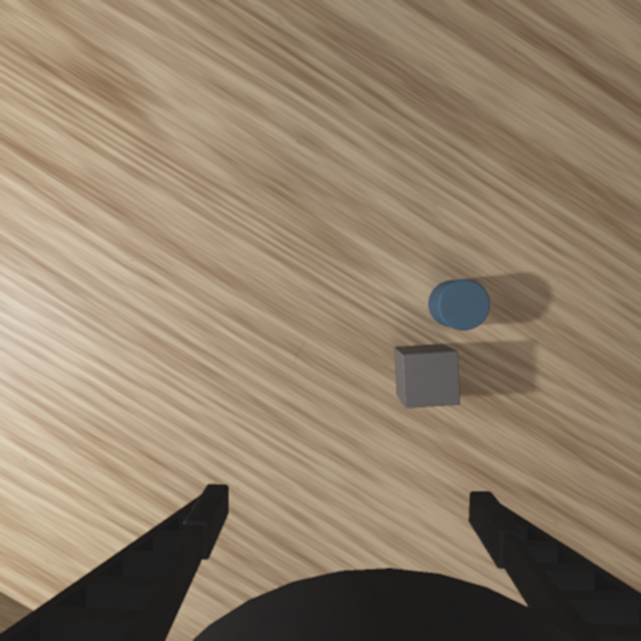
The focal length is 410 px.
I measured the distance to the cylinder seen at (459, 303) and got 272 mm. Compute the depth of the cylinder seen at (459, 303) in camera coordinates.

272 mm

